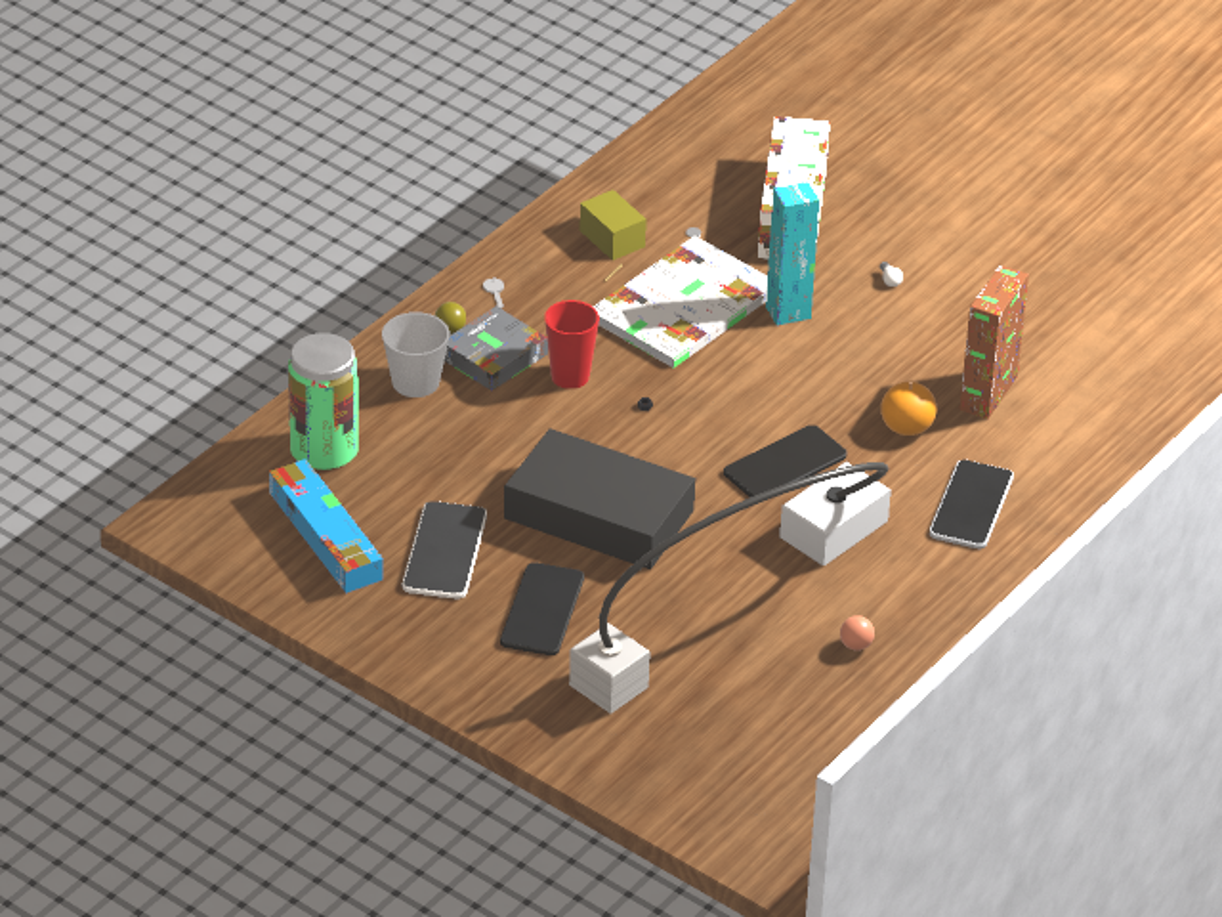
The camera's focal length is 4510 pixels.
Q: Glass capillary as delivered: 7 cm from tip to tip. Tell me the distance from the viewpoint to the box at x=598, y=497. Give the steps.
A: True span: about 20.8 cm
Edge pixels: (516, 470), (682, 527)
Apparent span = sqrt((682 - 516)^2 + (527 - 470)^2) = 176 px
Depth = focal length * true span / apparent span = 4510 * 20.8 / 176 = 533.0 cm
